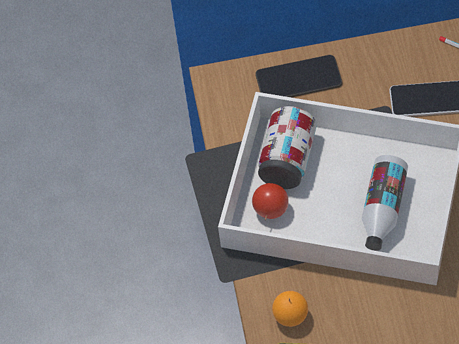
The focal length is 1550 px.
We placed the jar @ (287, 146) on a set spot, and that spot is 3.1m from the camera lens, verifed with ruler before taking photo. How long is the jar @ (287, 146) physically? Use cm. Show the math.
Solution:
Distance from the camera: about 310.0 cm (your figure)
Edges: (277, 184), (297, 107)
Apparent size = sqrt((297 - 277)^2 + (184 - 107)^2) = 80 px
True size = distance from the camera * apparent size / focal length = 310.0 * 80 / 1550 = 16.0 cm
